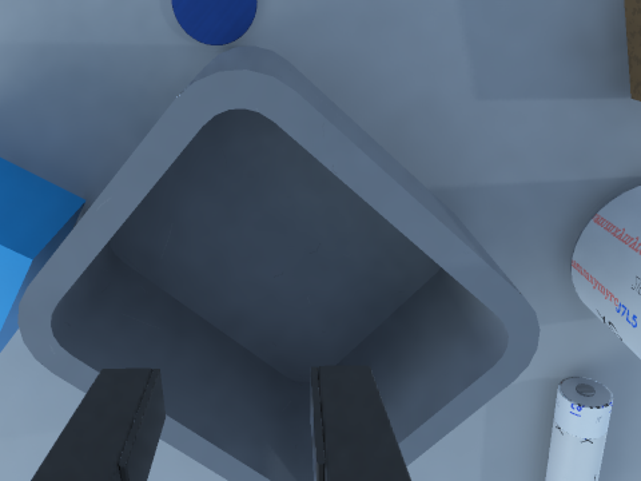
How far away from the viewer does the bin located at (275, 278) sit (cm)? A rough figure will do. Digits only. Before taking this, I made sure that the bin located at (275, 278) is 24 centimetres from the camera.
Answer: 24
